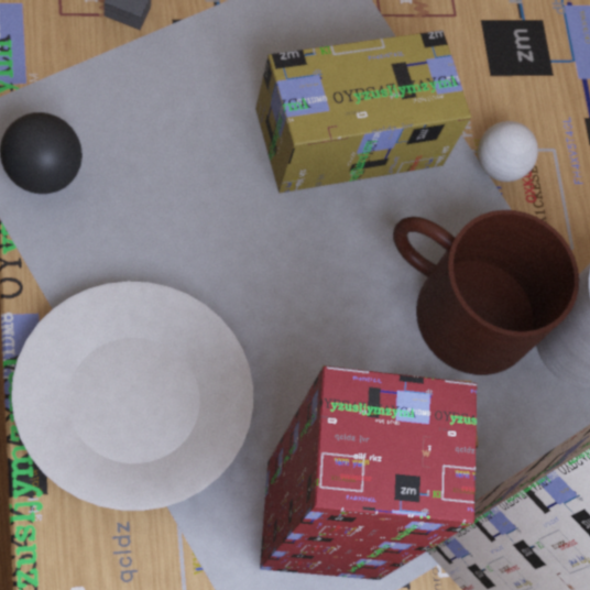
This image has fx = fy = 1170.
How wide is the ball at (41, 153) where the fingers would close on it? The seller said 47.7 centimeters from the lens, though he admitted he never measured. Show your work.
Depth ≈ 74.3 cm
Endpoints: (11, 123), (69, 182)
Apparent size = √((69 − 11)² + (182 − 123)²) = 83 px
Physical size = depth × apparent size / focal length = 74.3 × 83 / 1170 = 5.3 cm
